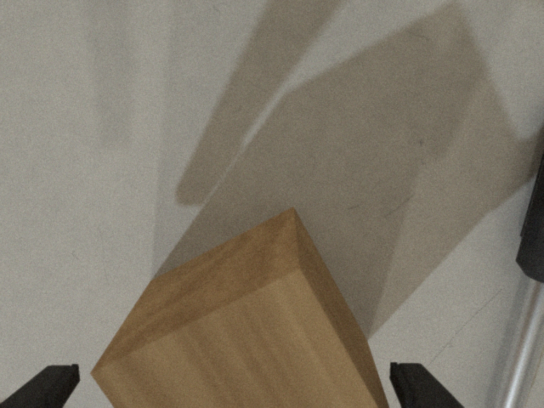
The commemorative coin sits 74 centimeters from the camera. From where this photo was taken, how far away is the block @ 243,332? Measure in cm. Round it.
11 centimeters

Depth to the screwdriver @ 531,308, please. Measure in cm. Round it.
15 centimeters

